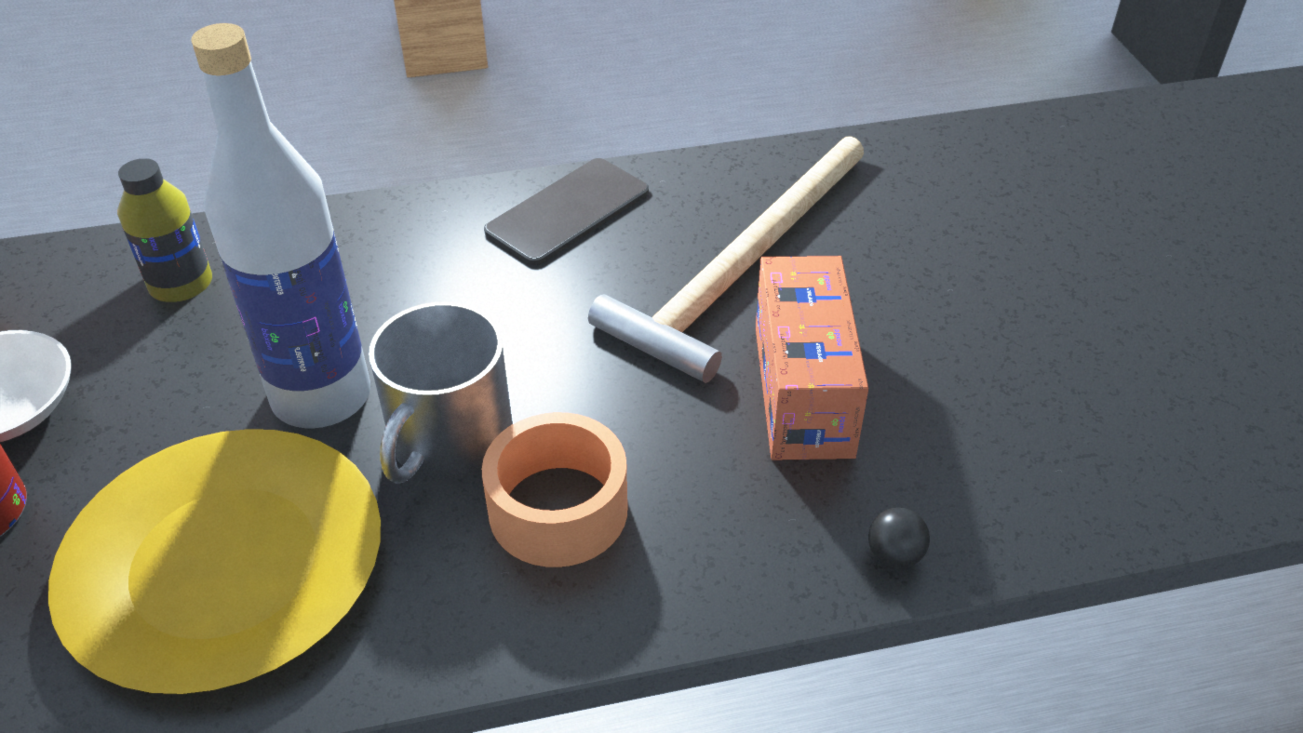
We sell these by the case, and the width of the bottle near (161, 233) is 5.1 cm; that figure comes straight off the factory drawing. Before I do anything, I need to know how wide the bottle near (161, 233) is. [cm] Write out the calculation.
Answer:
Physical size = 5.1 cm, as given
There's nothing to calculate: the width is 5.1 cm.
